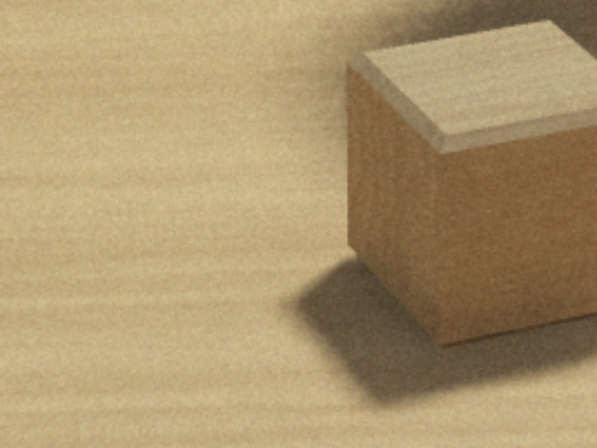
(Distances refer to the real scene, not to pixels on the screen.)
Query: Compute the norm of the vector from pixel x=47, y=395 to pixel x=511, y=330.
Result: 4.4 centimetres.
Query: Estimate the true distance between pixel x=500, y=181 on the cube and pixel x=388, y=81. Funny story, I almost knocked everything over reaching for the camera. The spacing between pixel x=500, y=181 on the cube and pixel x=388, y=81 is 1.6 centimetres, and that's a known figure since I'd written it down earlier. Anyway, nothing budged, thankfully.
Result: 1.6 centimetres.
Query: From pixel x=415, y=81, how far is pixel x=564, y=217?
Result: 1.9 centimetres.
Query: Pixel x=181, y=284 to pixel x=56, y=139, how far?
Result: 3.6 centimetres.
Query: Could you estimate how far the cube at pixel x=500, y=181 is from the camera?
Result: 31.8 centimetres.
